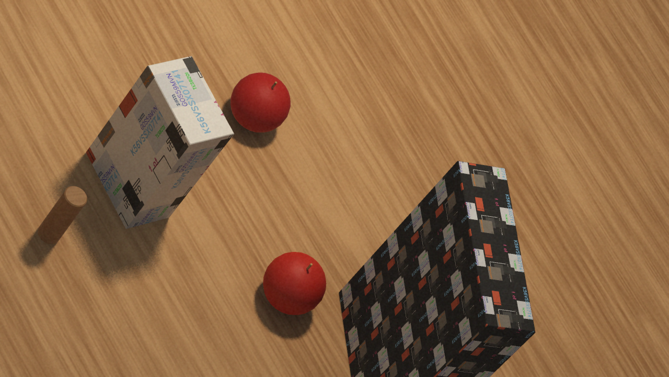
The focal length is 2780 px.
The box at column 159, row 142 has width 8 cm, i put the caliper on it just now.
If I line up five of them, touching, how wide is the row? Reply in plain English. That comes to 40 cm.
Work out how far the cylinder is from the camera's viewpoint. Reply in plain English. It's 202 cm away.
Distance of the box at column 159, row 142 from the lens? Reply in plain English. It's 203 cm away.
